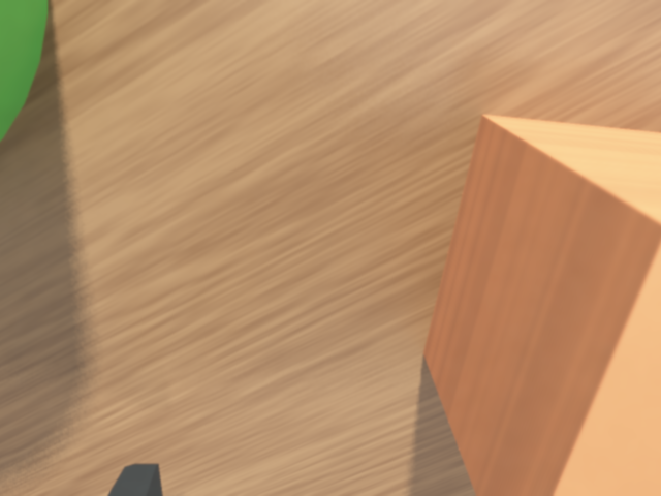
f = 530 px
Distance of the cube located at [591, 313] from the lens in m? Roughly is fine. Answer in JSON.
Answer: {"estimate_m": 0.06}
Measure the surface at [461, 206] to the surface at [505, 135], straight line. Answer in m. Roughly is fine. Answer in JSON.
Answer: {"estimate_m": 0.02}
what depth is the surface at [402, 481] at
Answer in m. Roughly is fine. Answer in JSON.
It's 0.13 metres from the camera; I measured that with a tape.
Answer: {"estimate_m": 0.13}
